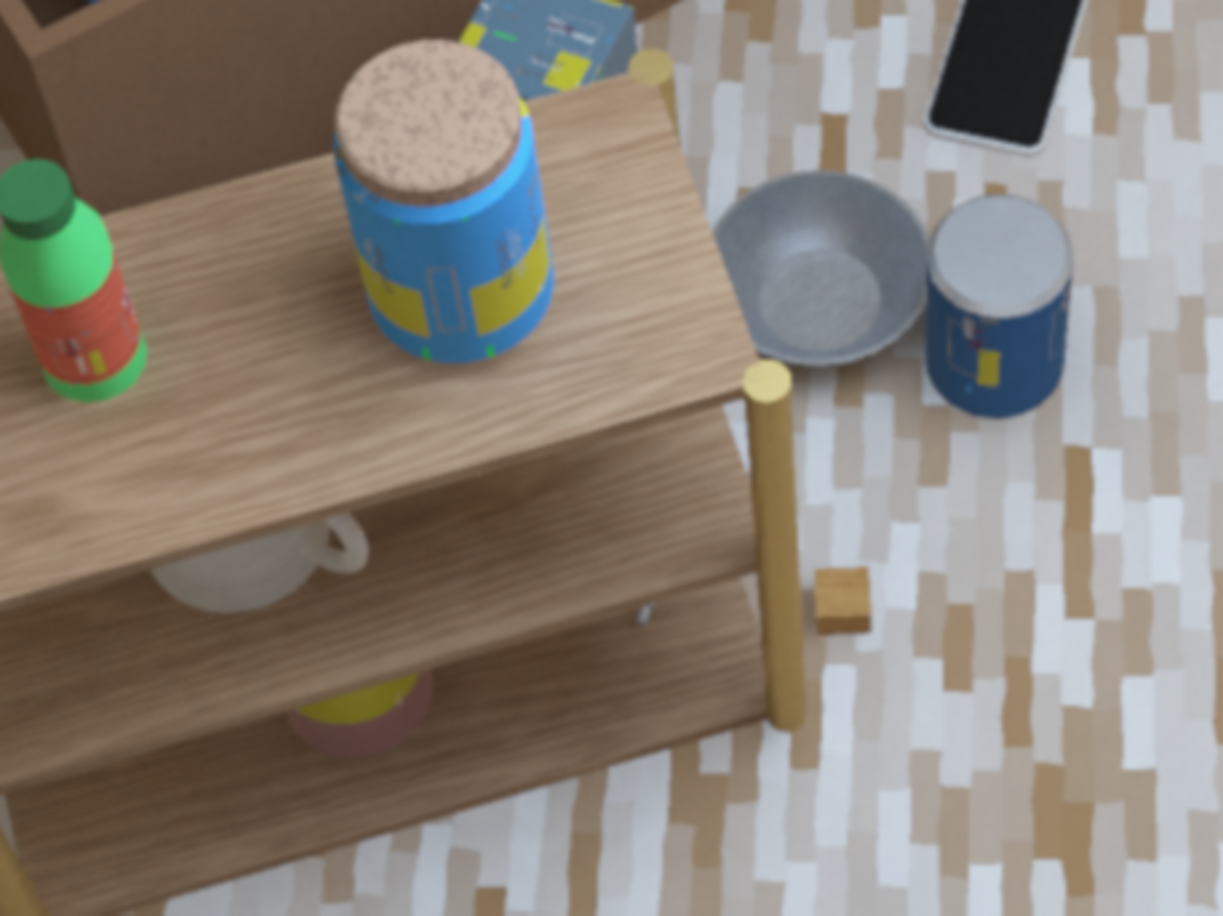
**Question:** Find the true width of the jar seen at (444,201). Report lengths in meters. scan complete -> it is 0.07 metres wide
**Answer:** 0.07 metres.

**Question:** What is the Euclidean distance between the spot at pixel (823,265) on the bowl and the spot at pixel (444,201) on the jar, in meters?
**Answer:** 0.49 metres.

